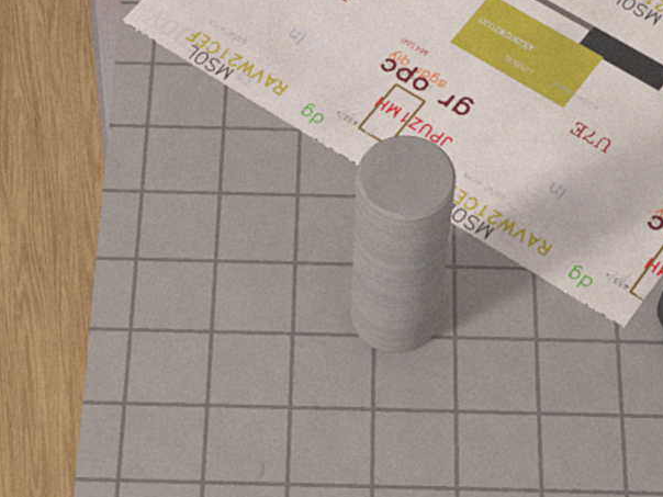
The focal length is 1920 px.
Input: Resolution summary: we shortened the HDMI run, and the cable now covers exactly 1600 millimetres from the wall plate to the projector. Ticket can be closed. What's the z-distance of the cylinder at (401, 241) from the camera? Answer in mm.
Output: 558 millimetres.
